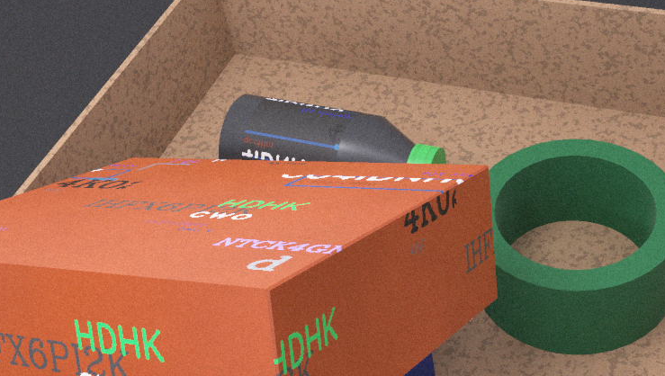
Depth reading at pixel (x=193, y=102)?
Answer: Approximately 69.3 centimeters
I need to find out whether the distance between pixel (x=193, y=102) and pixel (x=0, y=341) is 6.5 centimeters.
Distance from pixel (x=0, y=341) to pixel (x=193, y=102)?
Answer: Approximately 33.2 centimeters
